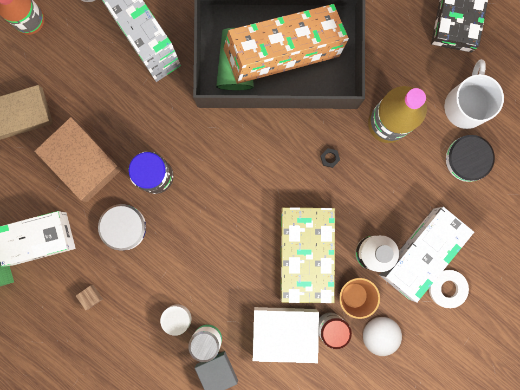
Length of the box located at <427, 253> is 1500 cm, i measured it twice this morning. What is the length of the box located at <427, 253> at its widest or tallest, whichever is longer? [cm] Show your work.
1500 cm can't be right, so I'll go by the picture.
Depth ≈ 162.8 cm
Opposite edges: (397, 290), (456, 217)
Span in the image = √((456 - 397)² + (290 - 217)²) = 94 px
Focal length ≈ 920 px
True span = depth × span in the image / focal length = 162.8 × 94 / 920 = 16.6 cm
